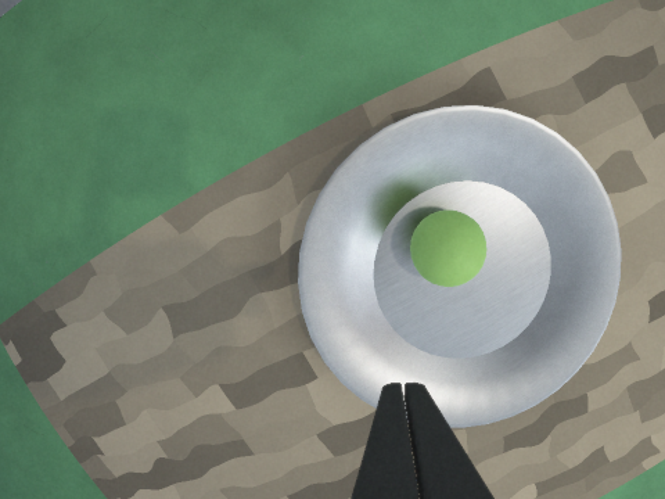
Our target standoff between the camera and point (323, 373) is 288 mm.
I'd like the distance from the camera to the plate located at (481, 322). 255 mm
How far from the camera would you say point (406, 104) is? 239 mm
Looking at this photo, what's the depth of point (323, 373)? 273 mm
